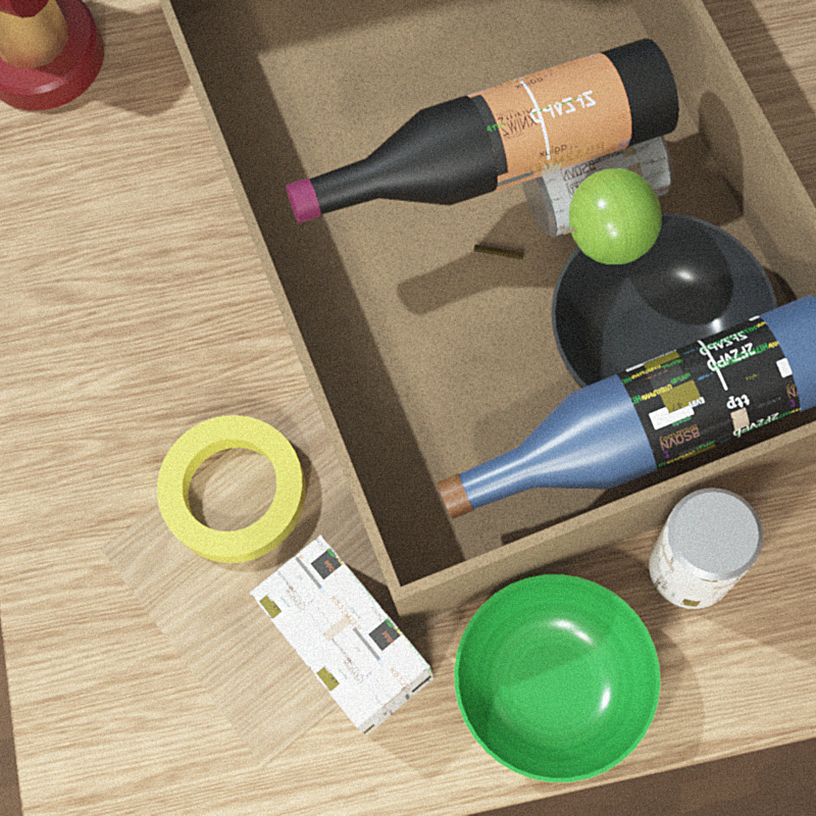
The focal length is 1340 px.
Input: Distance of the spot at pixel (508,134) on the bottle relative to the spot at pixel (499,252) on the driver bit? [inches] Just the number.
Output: 5.9
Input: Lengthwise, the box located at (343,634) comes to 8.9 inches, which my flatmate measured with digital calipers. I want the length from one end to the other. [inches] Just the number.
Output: 8.9
